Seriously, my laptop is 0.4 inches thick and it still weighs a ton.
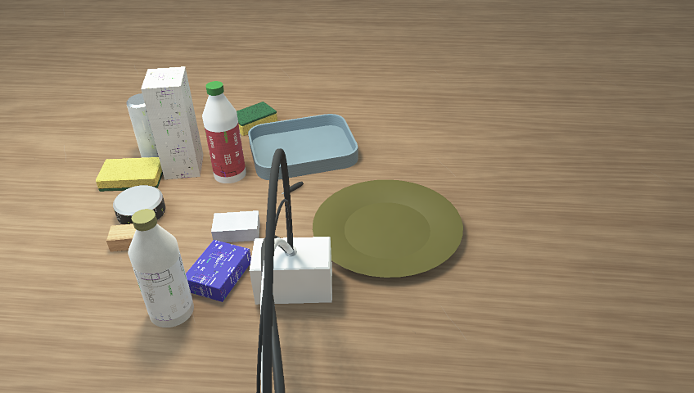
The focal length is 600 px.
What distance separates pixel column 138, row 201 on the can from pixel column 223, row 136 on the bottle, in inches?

approx. 7.3 inches

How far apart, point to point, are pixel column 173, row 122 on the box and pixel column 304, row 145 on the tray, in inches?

approx. 10.8 inches

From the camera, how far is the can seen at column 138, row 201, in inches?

approx. 41.4 inches

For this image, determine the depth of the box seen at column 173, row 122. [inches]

approx. 42.9 inches

